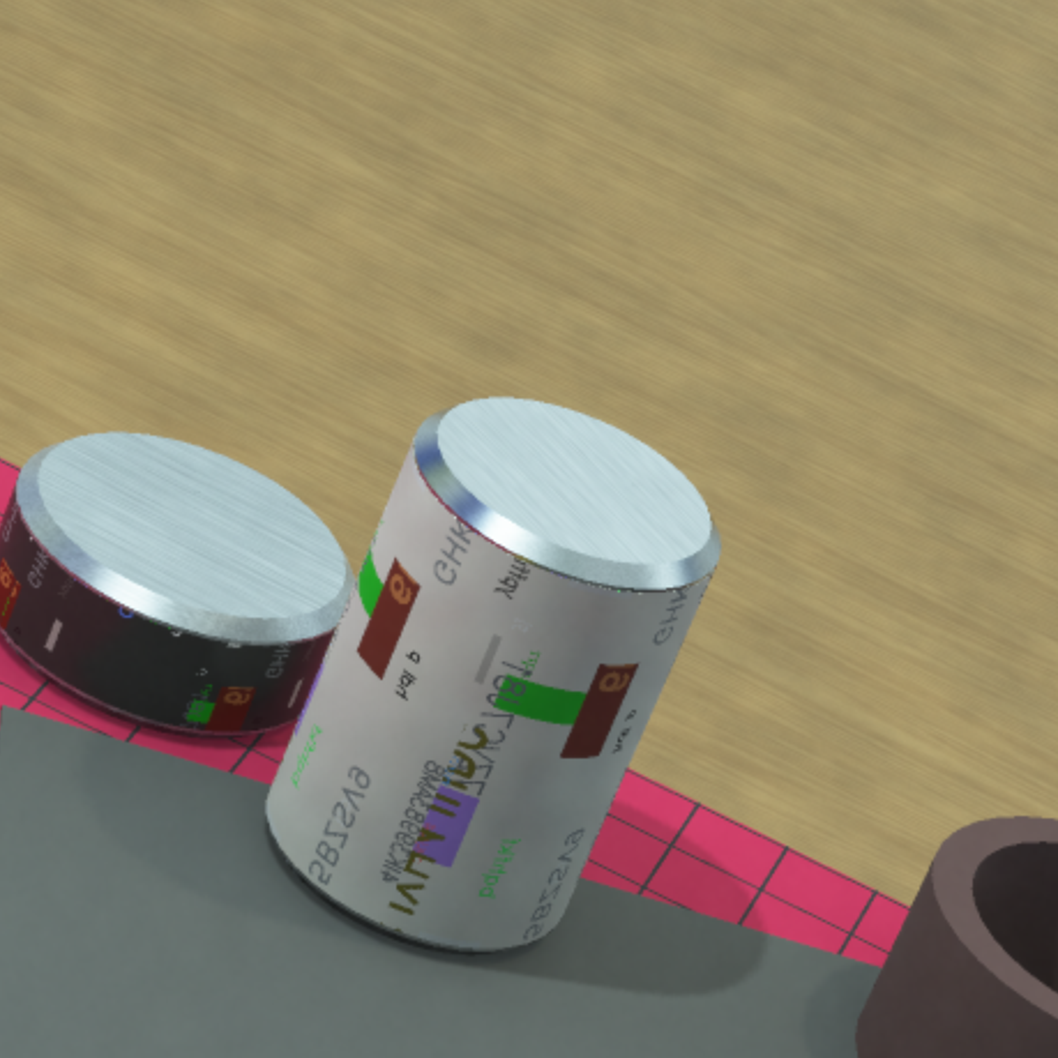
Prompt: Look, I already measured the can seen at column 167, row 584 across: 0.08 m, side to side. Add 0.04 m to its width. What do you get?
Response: 0.12 m.

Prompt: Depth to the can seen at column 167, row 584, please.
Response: About 1.59 m.

